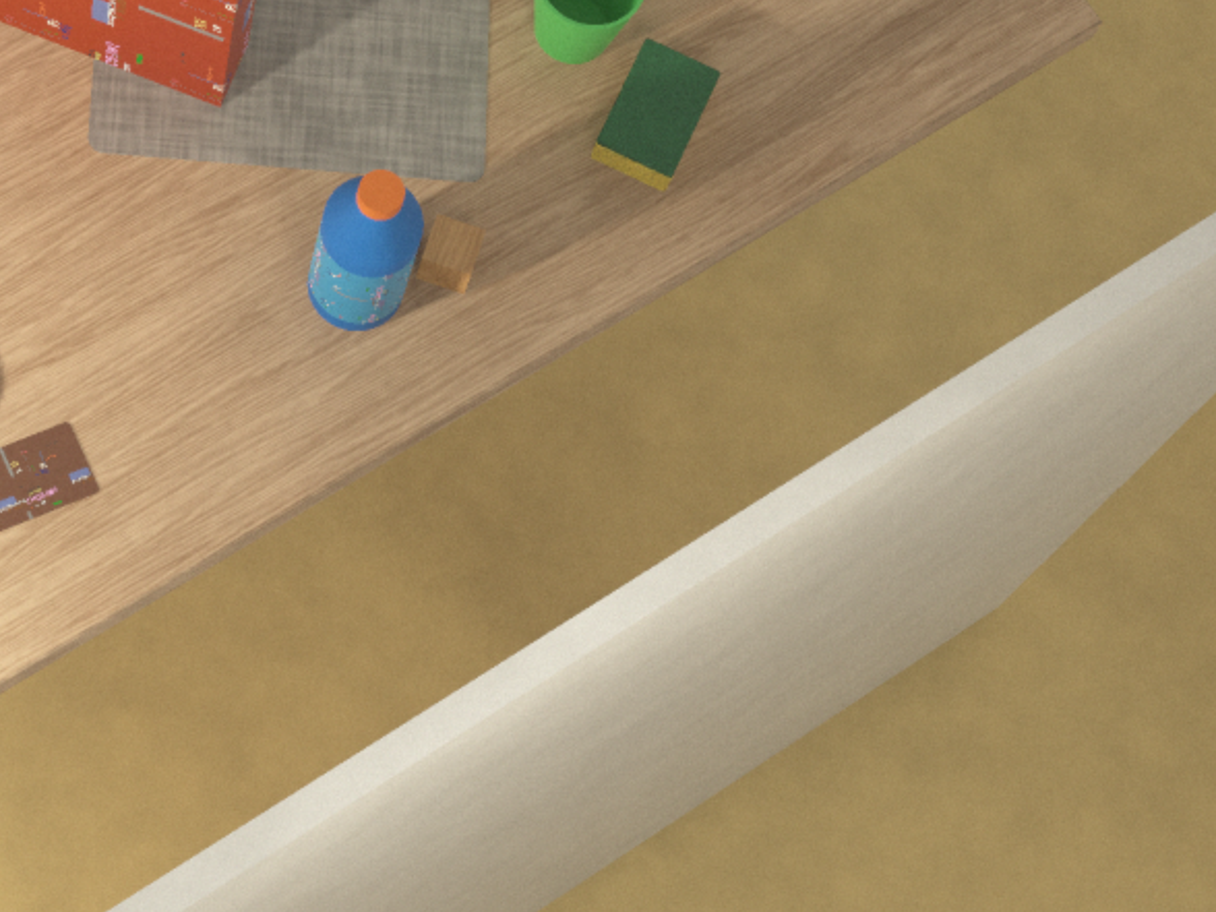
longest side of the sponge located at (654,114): 0.1 m
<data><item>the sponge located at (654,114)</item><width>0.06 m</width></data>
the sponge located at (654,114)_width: 0.06 m
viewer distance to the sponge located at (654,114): 2.45 m
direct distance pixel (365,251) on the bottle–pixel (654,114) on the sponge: 0.3 m
